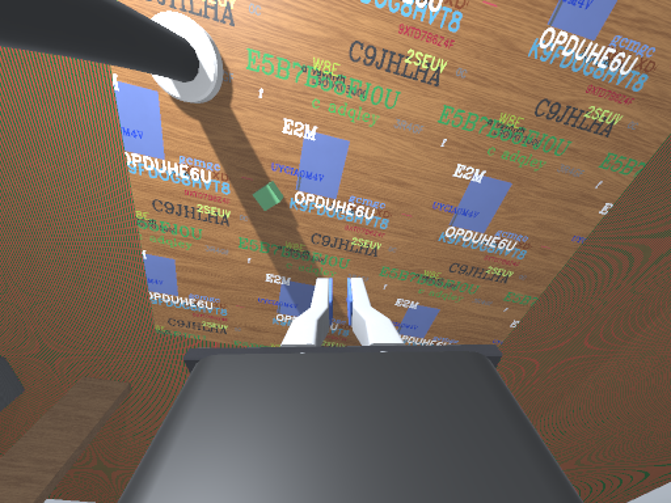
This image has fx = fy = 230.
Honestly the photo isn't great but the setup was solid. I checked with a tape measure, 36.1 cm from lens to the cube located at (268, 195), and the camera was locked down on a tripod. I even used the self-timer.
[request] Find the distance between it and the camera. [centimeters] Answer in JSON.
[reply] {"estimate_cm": 36.1}
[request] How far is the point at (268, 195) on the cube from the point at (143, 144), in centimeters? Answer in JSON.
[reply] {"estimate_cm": 20.2}
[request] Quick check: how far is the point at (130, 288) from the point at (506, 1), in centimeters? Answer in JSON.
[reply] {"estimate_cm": 184.3}
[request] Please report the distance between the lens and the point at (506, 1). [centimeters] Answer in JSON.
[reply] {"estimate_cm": 28.3}
